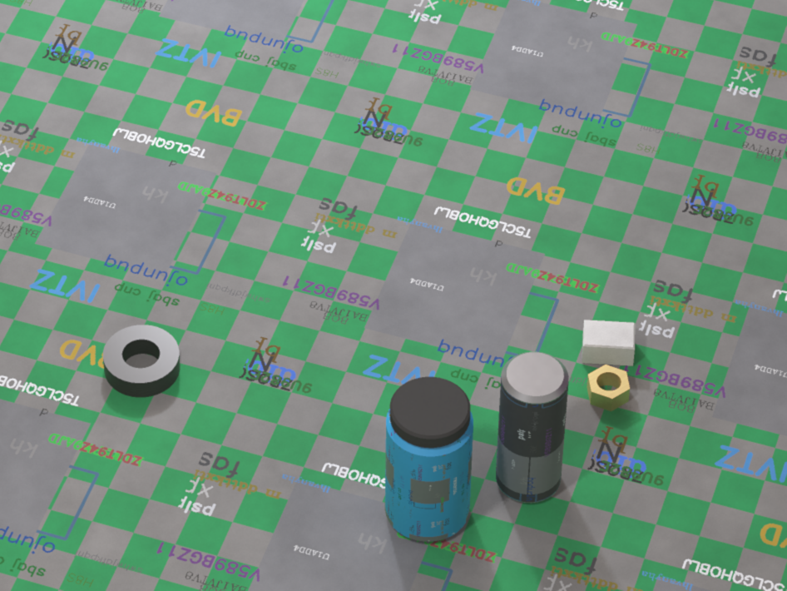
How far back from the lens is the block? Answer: 2.69 m
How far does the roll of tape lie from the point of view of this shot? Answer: 2.69 m
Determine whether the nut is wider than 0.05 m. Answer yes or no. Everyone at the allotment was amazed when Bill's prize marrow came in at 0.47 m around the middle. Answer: No
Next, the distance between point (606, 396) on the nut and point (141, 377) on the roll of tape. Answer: 0.39 m
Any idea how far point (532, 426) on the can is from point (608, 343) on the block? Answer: 0.19 m
